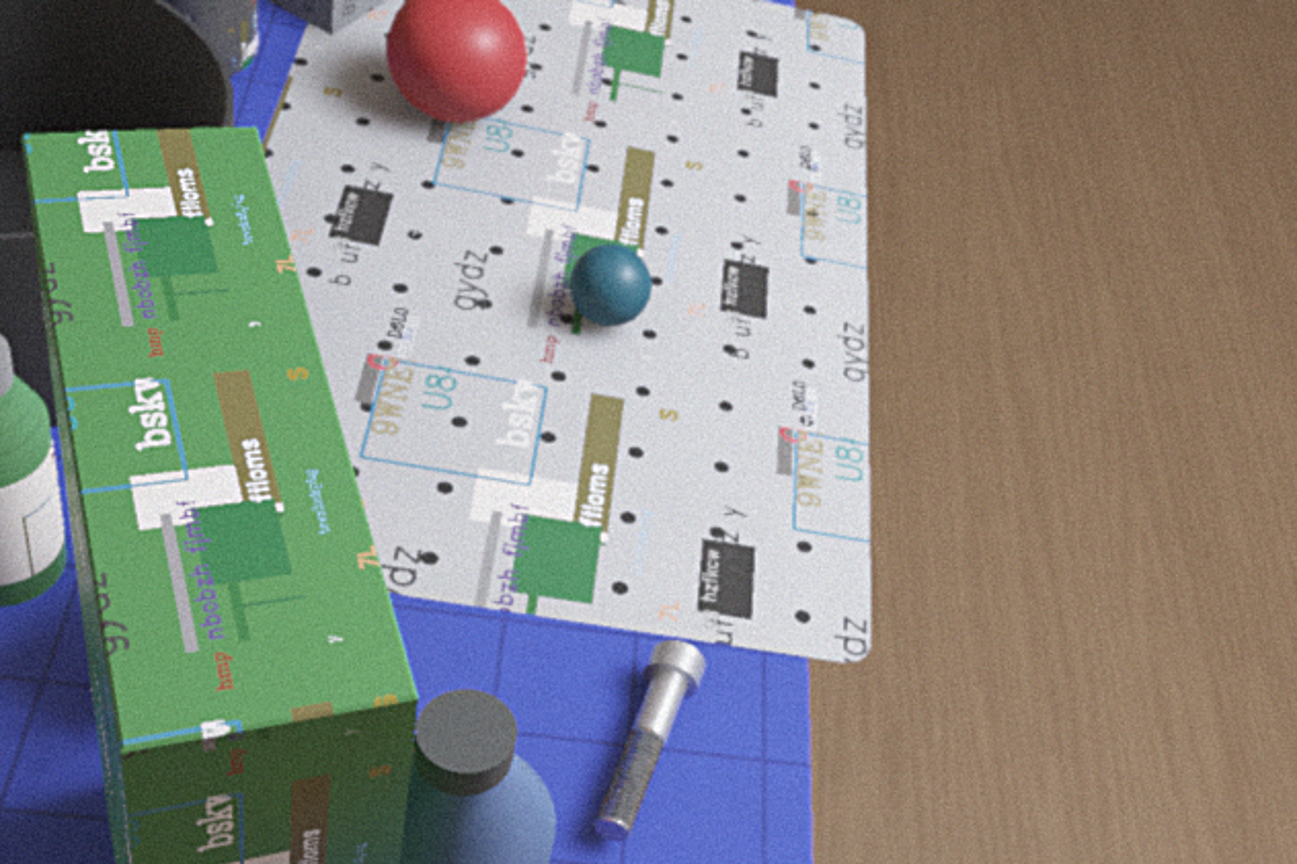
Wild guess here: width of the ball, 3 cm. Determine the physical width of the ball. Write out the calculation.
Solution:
Distance ~ 86.9 cm
Edges: (569, 285), (651, 285)
Span in pixels = 651 - 569 = 82 px
Focal length ~ 1700 px
Actual span = distance * span in pixels / focal length = 86.9 * 82 / 1700 = 4.2 cm
